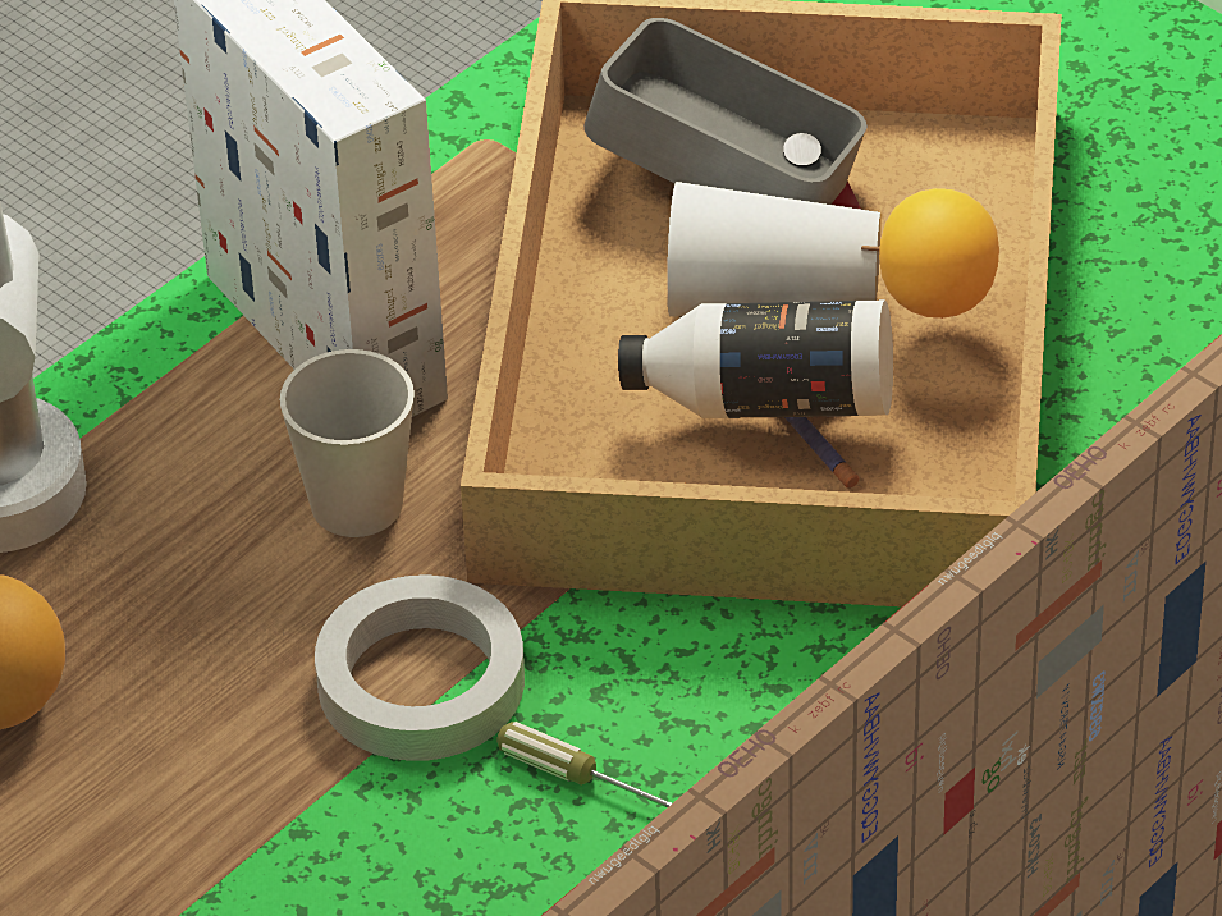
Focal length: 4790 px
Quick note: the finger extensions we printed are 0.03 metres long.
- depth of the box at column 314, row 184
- 2.52 metres
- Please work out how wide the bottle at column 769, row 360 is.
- 0.06 metres
